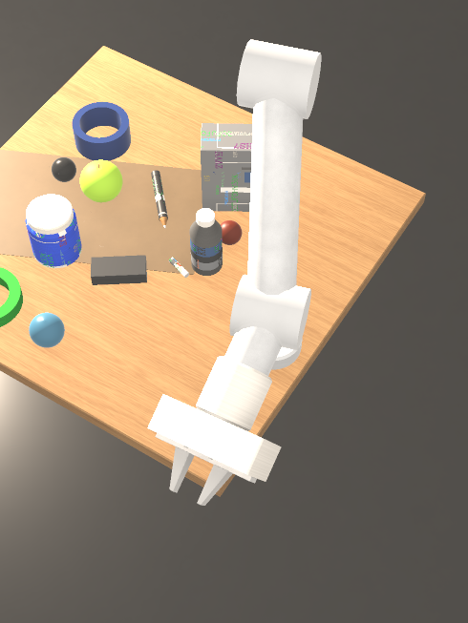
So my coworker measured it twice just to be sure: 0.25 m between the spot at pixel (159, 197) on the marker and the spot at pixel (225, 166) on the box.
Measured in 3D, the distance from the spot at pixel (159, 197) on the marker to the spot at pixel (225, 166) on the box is 0.25 m.
